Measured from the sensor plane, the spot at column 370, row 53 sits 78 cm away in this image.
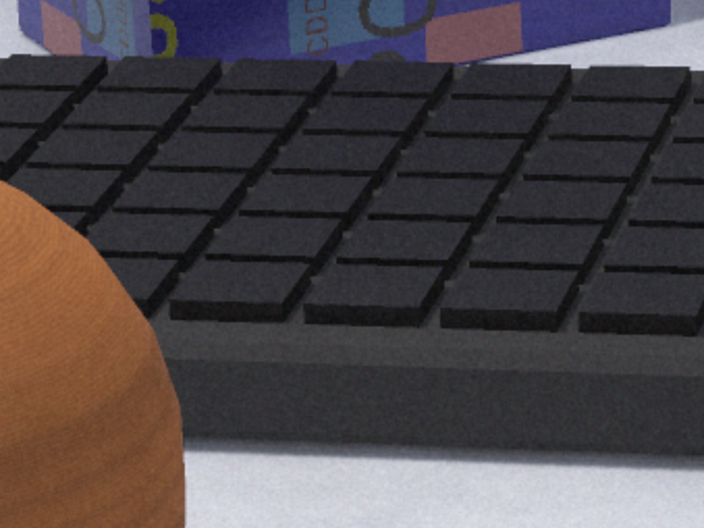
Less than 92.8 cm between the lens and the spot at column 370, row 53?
Yes

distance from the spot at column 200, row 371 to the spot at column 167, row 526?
I get 11.2 cm.

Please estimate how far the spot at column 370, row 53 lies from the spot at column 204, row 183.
I get 10.8 cm.

